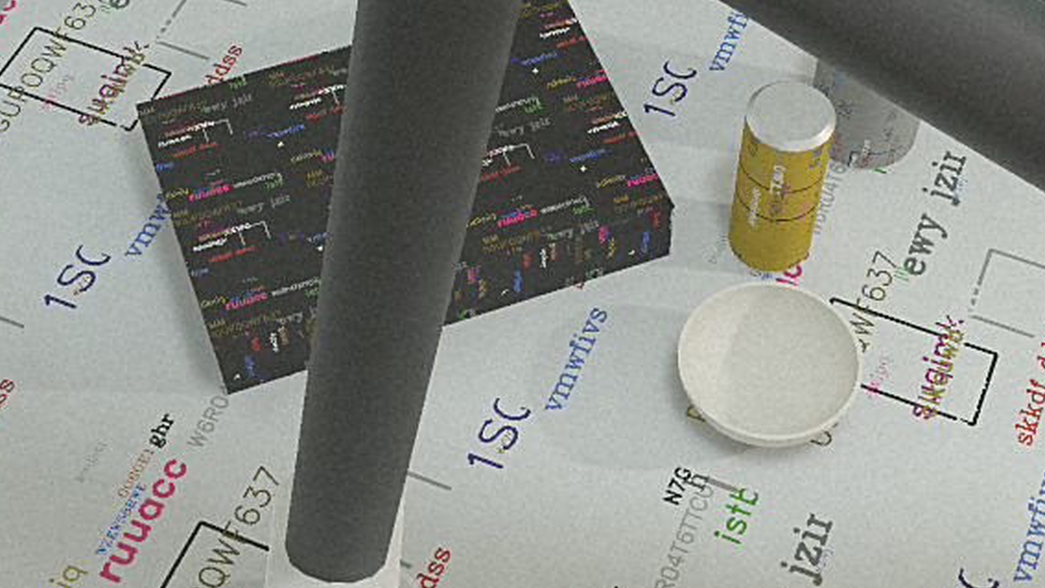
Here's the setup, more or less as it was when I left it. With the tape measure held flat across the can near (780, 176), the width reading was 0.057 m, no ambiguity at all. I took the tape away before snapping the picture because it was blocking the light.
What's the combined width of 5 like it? Going by the figure you gave, it's 0.285 m.
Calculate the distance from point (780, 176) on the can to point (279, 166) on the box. Measured point to point, point (780, 176) on the can and point (279, 166) on the box are 0.344 m apart.
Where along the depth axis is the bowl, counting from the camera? The distance between the lens and the bowl is 1.238 m.
